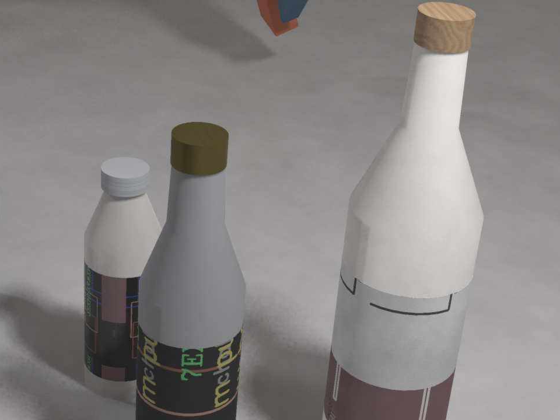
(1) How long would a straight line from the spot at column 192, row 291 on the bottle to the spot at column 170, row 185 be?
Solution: 5.9 cm
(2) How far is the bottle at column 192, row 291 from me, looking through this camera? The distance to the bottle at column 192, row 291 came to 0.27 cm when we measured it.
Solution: That 0.27 cm doesn't fit this picture. I'd estimate 60.1 cm.
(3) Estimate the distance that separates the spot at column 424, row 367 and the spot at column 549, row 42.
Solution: 93.9 cm
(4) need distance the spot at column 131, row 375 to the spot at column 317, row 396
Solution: 12.9 cm
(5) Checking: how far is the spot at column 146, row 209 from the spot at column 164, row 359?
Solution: 12 cm
